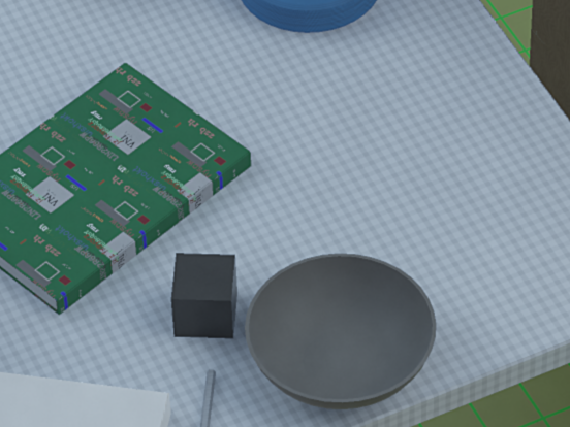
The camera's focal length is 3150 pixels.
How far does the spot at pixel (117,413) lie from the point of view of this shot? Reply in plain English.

It's about 244 cm away.

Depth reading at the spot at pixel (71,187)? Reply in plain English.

260 cm or so.

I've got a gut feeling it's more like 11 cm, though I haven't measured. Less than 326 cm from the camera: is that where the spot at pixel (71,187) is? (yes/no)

yes

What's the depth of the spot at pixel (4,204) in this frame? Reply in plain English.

Around 259 cm.

